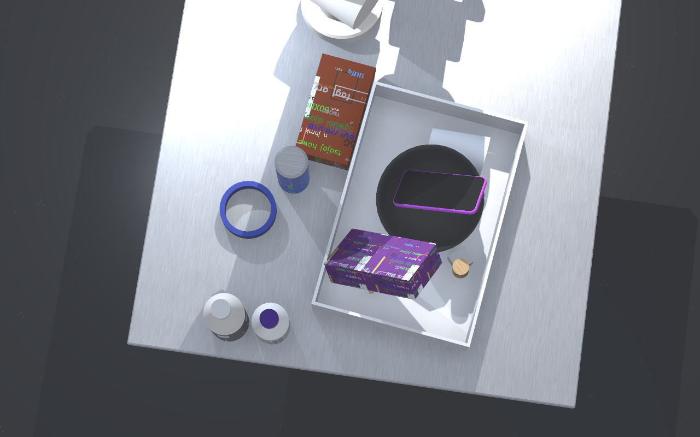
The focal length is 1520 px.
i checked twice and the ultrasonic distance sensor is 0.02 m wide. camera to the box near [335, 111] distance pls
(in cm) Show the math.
Physical size: about 9.3 cm
Opposite edges: (307, 104), (362, 119)
Apparent size = sqrt((362 - 307)^2 + (119 - 104)^2) = 57 px
Distance = focal length * physical size / apparent size = 1520 * 9.3 / 57 = 248.0 cm
